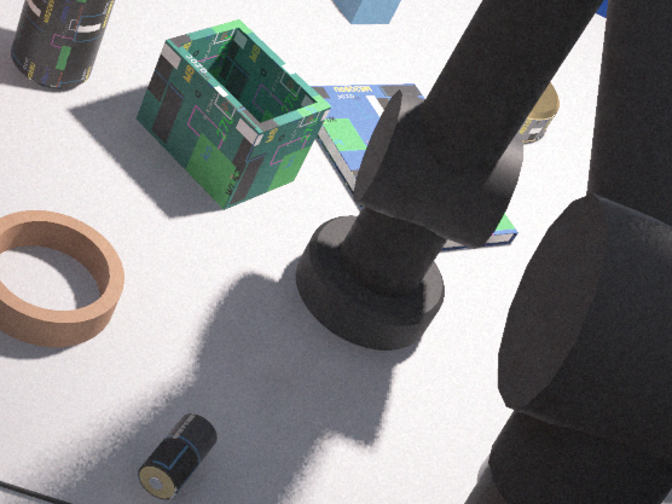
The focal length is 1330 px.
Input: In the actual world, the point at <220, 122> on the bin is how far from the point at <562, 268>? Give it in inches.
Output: roughly 20.2 inches
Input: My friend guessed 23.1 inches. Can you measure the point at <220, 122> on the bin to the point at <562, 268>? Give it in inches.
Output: roughly 20.2 inches
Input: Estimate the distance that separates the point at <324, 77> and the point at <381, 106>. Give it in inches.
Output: roughly 2.3 inches
